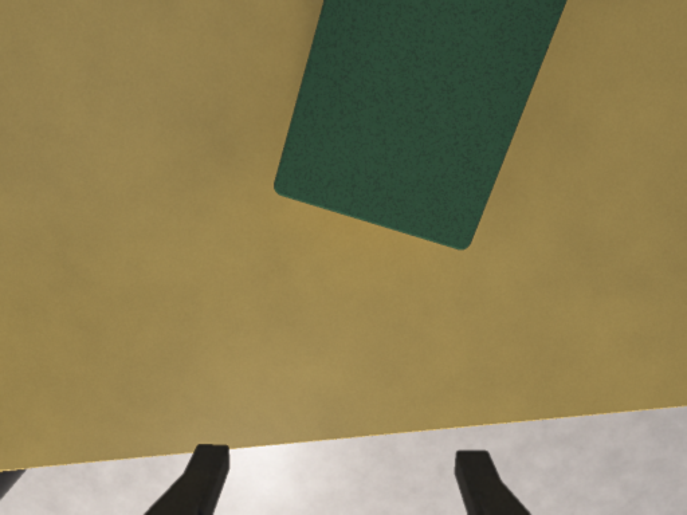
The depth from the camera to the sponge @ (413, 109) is 16.9 centimetres.
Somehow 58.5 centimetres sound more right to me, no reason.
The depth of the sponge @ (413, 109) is 16.9 centimetres.
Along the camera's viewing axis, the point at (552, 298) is 23.2 centimetres out.
